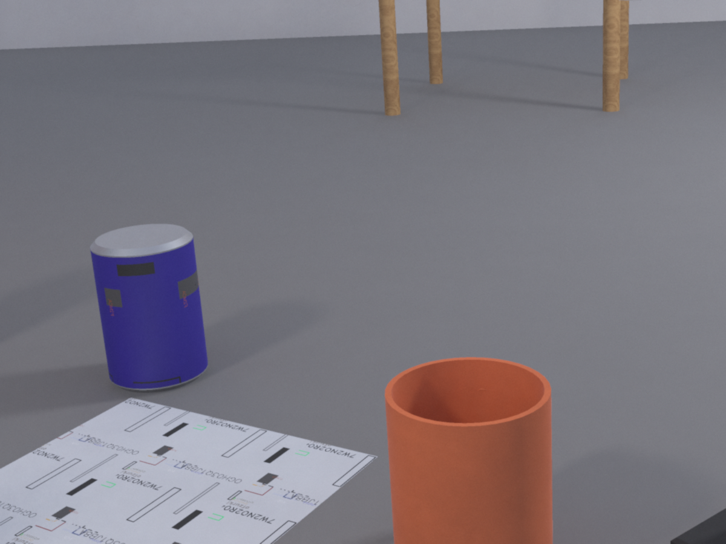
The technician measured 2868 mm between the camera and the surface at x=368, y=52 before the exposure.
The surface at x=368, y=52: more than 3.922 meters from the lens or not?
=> no
